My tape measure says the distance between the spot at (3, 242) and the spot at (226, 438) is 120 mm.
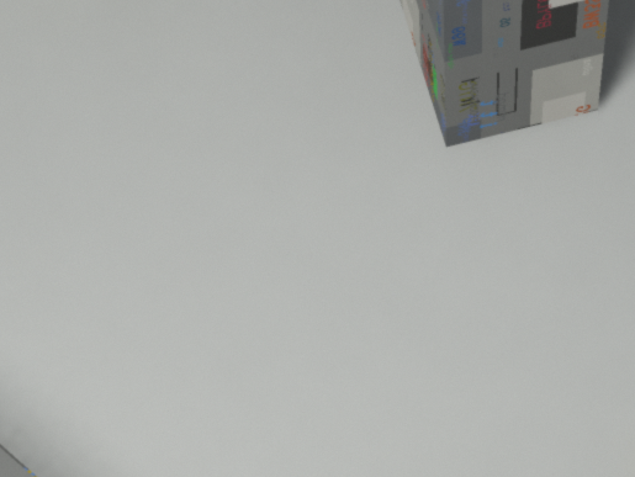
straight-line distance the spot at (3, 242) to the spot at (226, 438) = 120 mm.
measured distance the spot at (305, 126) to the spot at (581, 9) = 130 mm.
